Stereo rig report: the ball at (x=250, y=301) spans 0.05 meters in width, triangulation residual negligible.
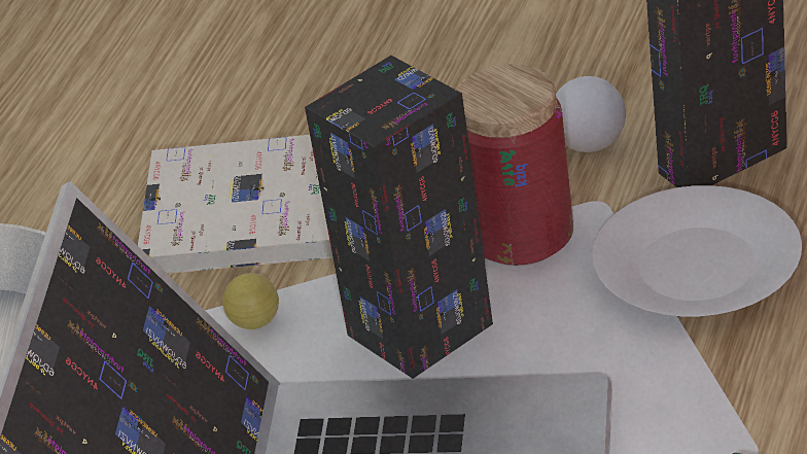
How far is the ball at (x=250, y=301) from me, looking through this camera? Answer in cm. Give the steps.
True span ≈ 5.0 cm (given)
Opposite edges: (222, 301), (278, 301)
Apparent span = 278 - 222 = 56 px
Focal length ≈ 2360 px
Distance = focal length × true span / apparent span = 2360 × 5.0 / 56 = 210.7 cm
